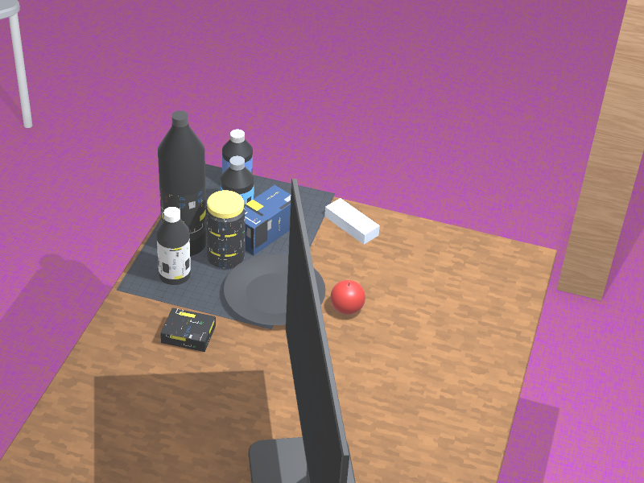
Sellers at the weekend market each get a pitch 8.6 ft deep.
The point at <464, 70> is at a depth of 14.6 ft.
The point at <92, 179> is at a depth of 12.8 ft.
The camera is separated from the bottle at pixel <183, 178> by 7.5 ft.
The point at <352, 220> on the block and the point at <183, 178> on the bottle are 1.3 ft apart.
